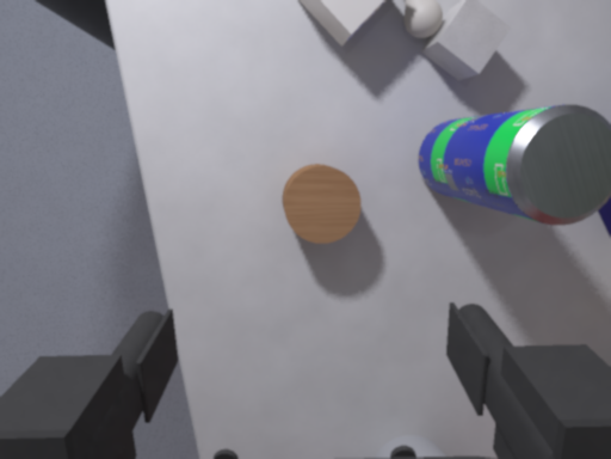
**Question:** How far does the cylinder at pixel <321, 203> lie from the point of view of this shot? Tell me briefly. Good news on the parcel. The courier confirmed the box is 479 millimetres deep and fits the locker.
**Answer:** Maybe 302 millimetres.

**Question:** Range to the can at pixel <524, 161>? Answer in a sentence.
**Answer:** It's 207 millimetres away.

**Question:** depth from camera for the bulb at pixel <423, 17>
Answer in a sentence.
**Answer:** I'd say 300 millimetres.

